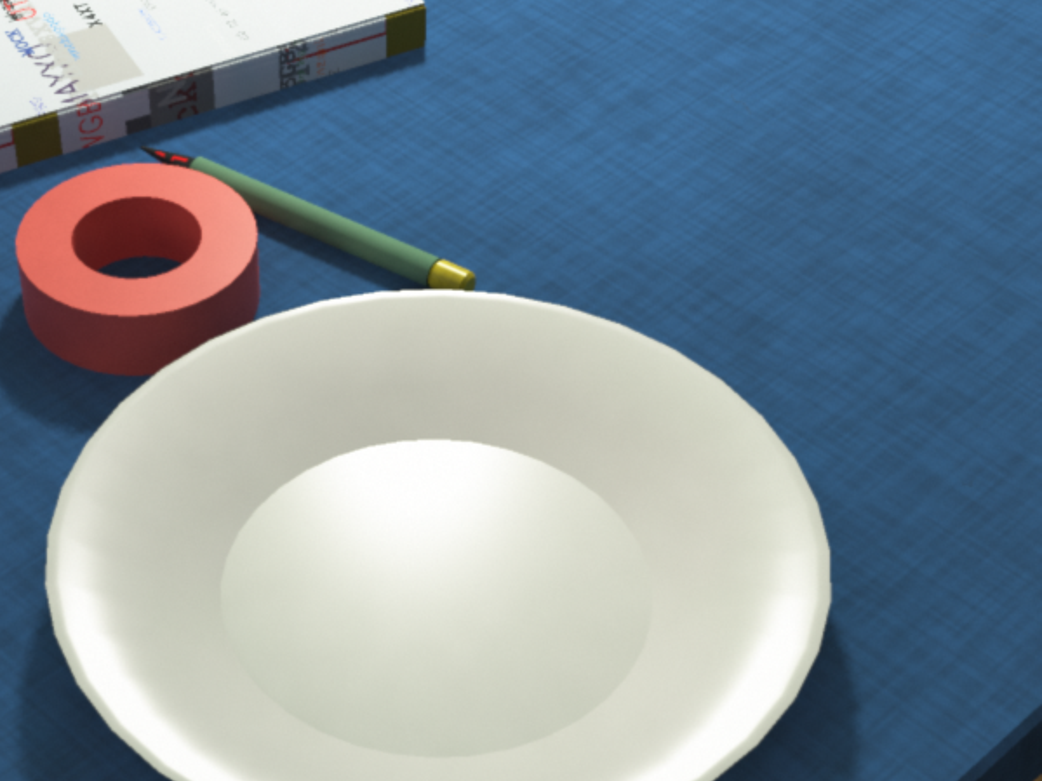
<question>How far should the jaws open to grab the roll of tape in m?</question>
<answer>0.057 m</answer>
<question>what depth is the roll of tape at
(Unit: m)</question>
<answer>0.608 m</answer>
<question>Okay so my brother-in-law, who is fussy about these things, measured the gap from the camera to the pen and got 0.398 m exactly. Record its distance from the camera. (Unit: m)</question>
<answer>0.398 m</answer>
